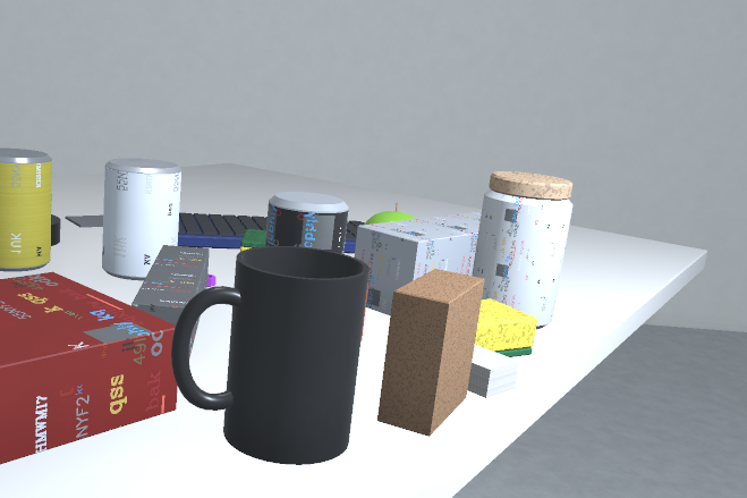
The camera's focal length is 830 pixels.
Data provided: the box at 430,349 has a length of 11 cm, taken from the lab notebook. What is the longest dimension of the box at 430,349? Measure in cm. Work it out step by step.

Real size = 11.0 cm (from the question)
There's nothing to calculate: the length is 11.0 cm.
